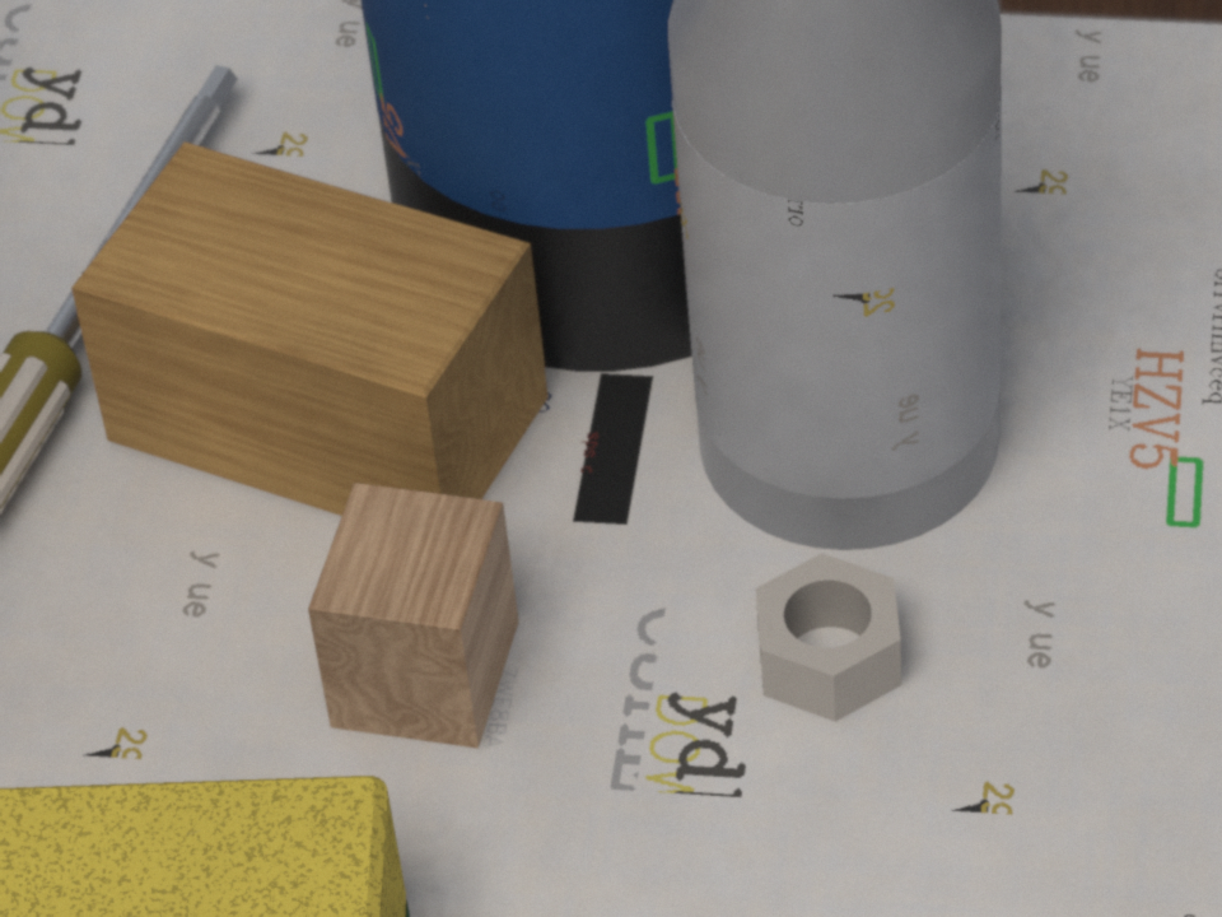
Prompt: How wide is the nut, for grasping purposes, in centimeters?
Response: roughly 2.6 cm

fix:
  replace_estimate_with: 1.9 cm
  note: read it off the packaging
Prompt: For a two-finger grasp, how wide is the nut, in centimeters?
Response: 1.9 cm

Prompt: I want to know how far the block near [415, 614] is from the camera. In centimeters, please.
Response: roughly 53.6 cm

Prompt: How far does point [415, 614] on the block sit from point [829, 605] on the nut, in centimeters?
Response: roughly 6.1 cm

